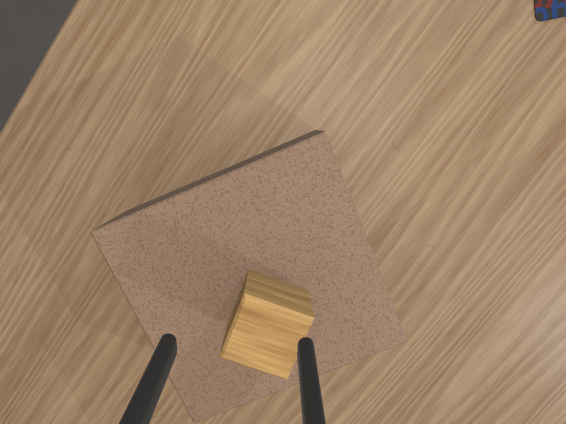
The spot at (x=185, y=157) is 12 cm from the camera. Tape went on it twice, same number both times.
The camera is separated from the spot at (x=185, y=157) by 12 cm.
